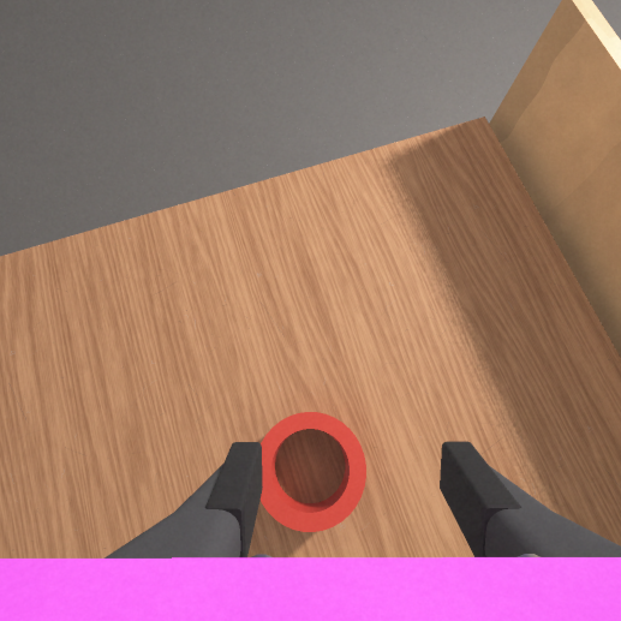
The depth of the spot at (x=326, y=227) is 510 mm.
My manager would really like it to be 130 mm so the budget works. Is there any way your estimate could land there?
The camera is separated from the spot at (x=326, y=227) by 510 mm.
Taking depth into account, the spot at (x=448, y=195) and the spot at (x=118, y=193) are 1277 mm apart.
